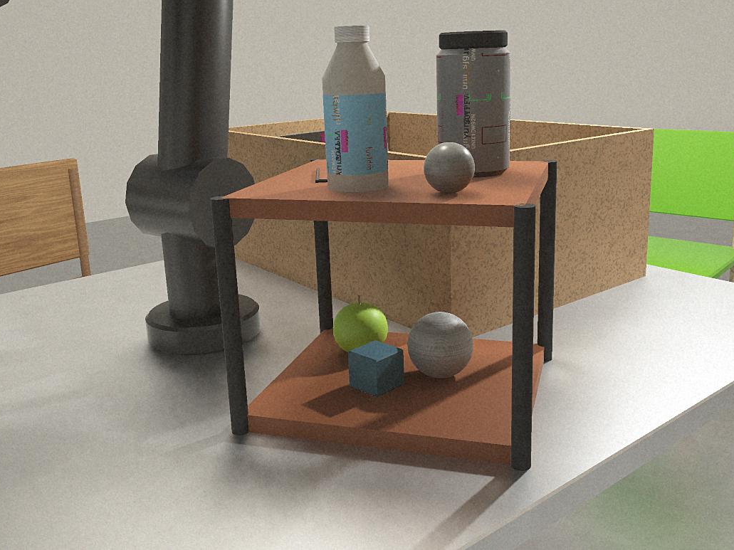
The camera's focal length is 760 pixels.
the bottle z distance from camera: 64 centimeters
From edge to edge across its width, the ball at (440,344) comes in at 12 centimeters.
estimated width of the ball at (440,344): 12 centimeters
